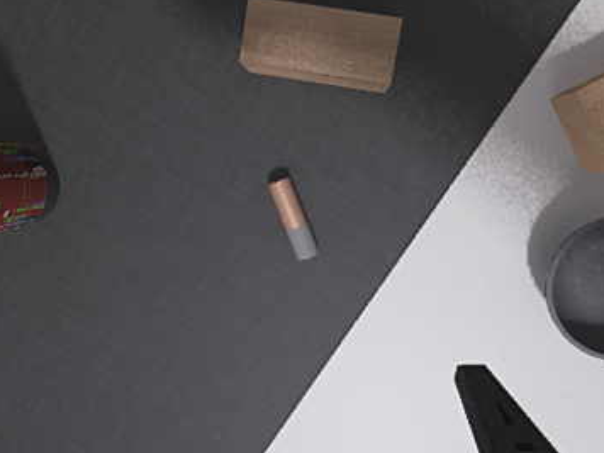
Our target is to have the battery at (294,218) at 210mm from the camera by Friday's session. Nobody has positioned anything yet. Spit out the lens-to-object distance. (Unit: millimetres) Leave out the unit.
332
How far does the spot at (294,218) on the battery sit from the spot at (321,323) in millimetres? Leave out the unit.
72
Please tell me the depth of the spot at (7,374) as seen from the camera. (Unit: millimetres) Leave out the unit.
371
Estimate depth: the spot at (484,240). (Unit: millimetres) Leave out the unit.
339
